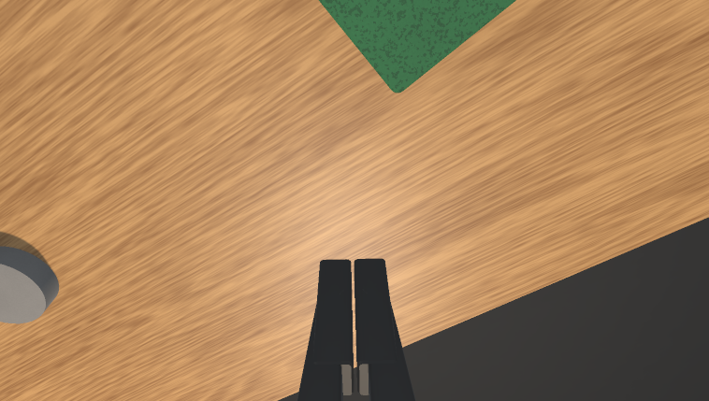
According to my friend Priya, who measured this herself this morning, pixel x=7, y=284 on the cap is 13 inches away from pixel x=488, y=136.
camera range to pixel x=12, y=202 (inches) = 10.3
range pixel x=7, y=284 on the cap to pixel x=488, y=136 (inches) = 13
